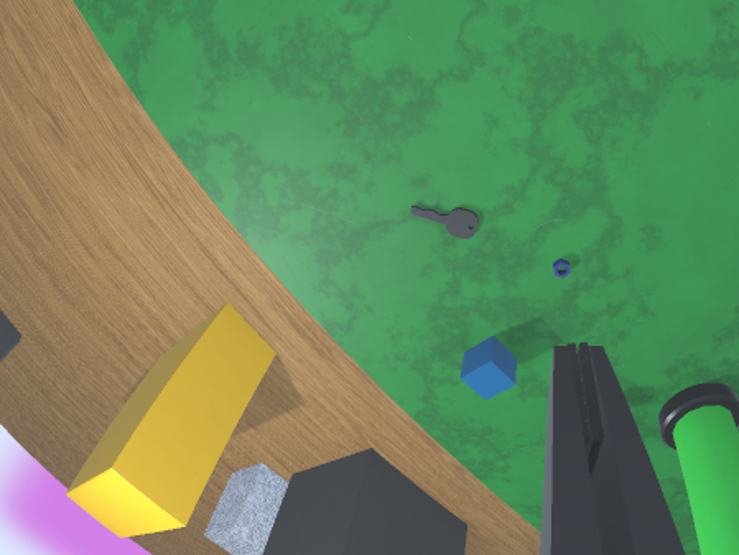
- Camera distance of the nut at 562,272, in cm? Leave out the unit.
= 36
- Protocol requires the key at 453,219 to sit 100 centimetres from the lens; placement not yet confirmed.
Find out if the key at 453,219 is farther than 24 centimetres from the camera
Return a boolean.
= true
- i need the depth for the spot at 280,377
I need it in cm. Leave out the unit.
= 177
